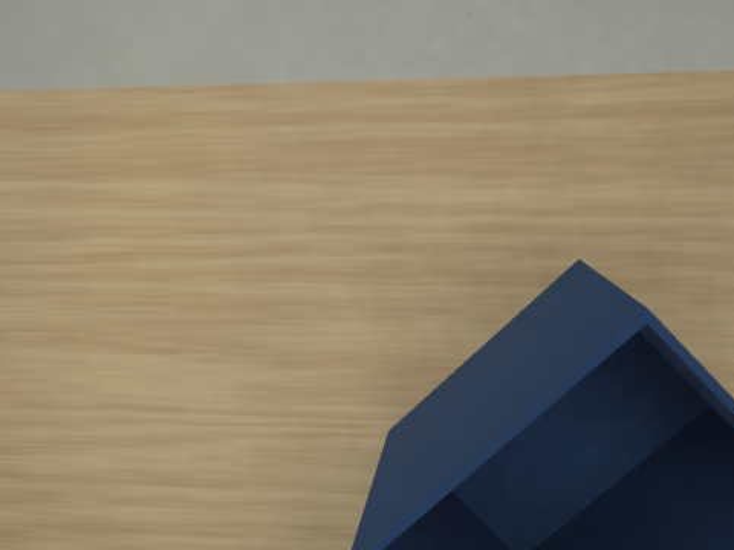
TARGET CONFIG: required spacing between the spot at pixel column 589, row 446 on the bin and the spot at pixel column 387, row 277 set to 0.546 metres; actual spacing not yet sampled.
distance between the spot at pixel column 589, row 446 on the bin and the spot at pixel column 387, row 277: 0.101 metres.
